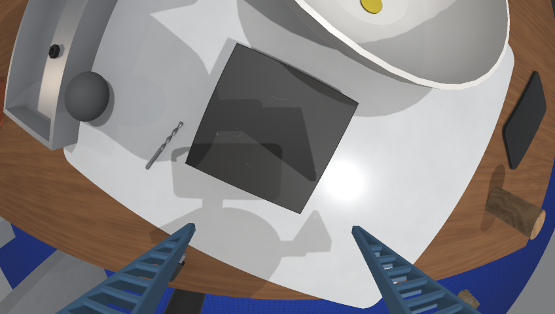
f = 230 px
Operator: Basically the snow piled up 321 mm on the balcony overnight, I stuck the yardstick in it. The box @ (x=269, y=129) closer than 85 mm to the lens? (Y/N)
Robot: N
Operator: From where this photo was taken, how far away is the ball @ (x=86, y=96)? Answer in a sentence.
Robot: The depth is 117 mm.
